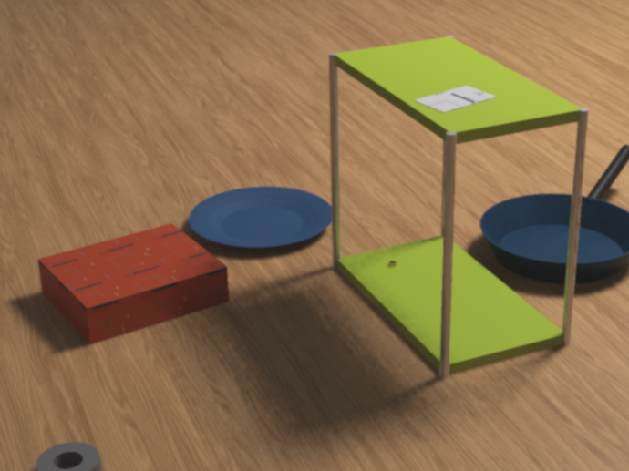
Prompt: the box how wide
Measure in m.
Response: 0.23

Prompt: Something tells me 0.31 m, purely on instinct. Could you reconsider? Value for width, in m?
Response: 0.23

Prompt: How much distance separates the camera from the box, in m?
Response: 1.67

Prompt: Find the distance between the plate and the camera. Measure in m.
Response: 1.98

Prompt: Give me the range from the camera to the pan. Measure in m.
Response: 1.93

